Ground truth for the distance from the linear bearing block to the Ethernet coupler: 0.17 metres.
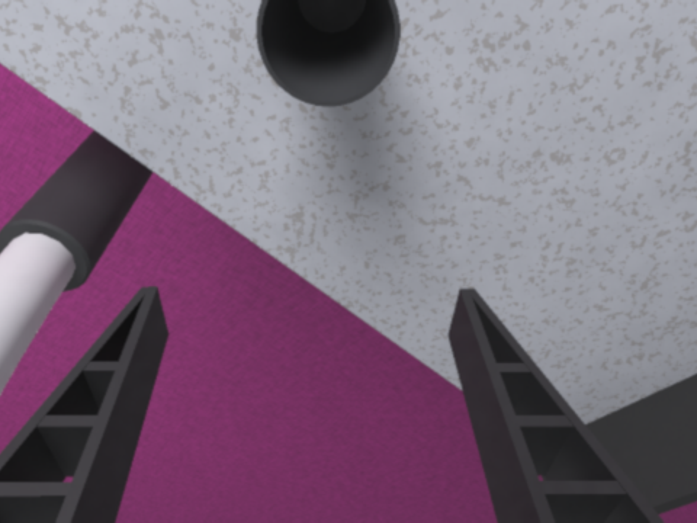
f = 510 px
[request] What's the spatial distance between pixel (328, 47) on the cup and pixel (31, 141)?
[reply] ~1.29 metres
